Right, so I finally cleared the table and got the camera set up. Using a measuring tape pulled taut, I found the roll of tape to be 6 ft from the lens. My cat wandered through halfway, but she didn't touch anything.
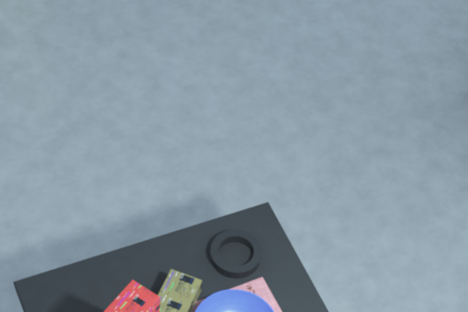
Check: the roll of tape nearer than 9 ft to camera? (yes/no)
yes
